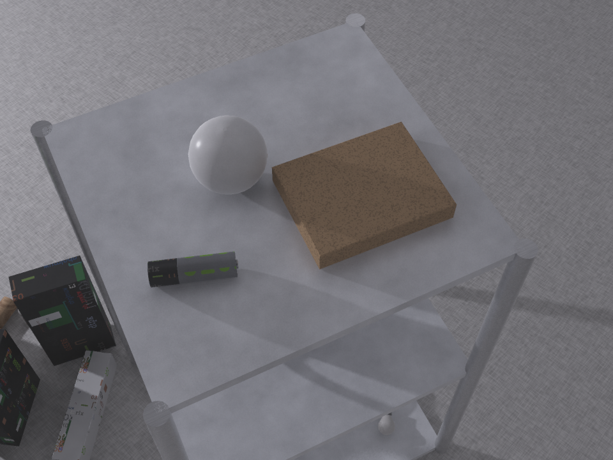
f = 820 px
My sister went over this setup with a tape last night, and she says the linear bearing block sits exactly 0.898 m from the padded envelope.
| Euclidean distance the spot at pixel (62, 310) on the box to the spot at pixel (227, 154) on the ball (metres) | 0.503 |
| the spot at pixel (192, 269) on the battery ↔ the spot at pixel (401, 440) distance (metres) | 0.564 |
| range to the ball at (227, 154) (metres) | 0.66 |
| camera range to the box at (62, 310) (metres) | 1.062 |
